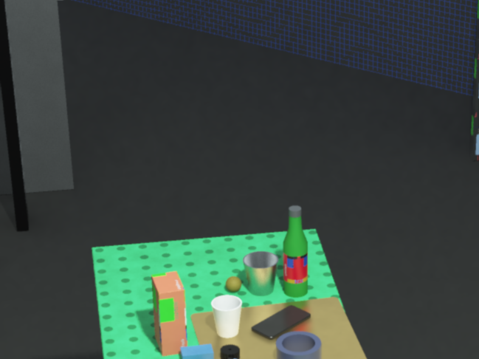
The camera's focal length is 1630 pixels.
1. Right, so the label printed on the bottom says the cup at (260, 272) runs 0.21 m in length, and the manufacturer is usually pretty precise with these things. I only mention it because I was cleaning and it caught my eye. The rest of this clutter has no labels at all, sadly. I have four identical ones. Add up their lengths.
0.84 m
